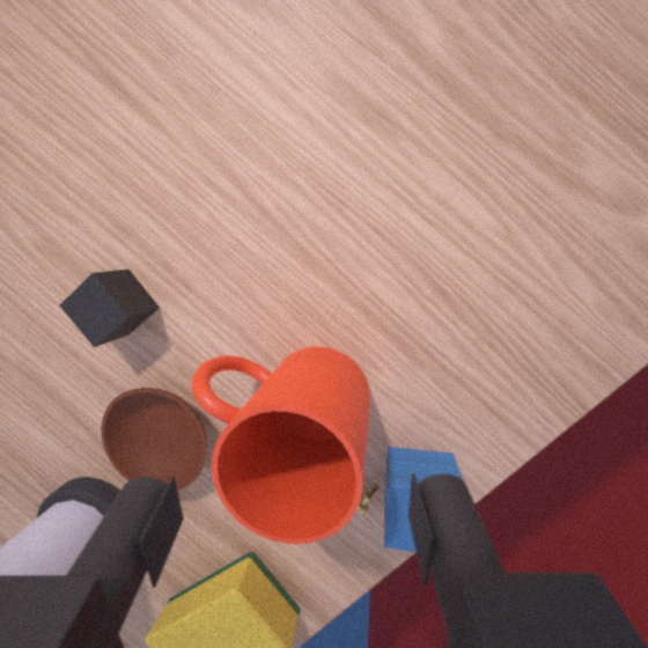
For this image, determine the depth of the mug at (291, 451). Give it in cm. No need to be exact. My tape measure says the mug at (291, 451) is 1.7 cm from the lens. That 1.7 cm doesn't fit this picture. I'd estimate 26 cm.
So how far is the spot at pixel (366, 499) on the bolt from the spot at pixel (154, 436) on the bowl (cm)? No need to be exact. 18 cm
